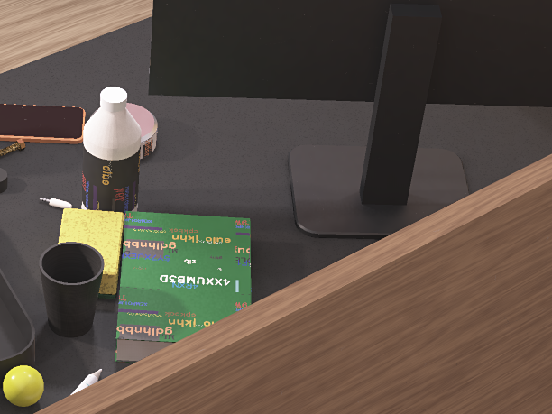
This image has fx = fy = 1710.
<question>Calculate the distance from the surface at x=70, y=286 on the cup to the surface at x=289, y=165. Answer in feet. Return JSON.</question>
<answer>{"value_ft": 1.4}</answer>
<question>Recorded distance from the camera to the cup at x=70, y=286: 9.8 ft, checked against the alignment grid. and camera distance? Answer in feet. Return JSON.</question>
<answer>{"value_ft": 9.8}</answer>
